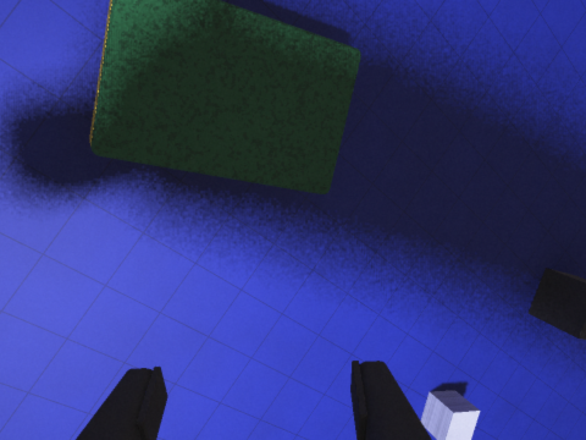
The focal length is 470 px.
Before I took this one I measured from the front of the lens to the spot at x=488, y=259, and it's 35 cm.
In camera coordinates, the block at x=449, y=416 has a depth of 34 cm.
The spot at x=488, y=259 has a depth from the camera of 35 cm.
